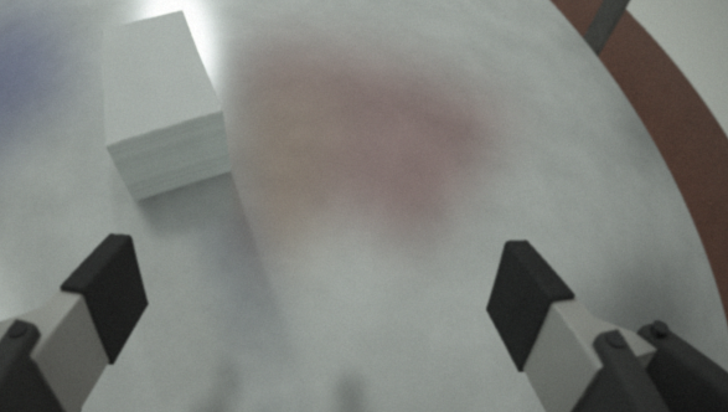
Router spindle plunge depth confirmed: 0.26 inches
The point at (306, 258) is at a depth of 9.1 inches.
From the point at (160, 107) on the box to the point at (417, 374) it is 8.7 inches.
